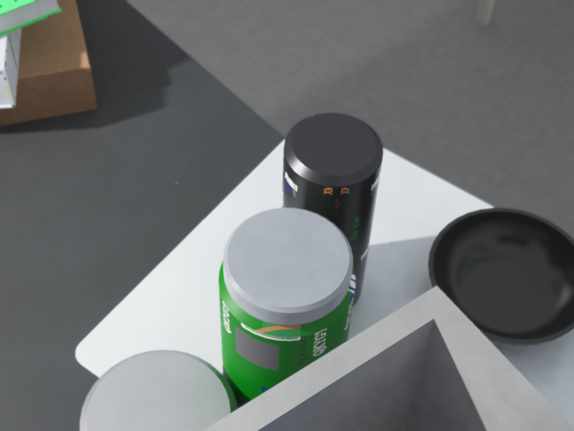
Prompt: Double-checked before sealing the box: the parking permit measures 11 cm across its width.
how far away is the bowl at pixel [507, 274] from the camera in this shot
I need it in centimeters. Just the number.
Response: 62.3

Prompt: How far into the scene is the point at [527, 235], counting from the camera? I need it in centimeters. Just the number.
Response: 63

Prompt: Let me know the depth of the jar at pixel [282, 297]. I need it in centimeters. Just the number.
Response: 46.9

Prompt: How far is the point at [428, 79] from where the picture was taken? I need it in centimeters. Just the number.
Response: 200.1

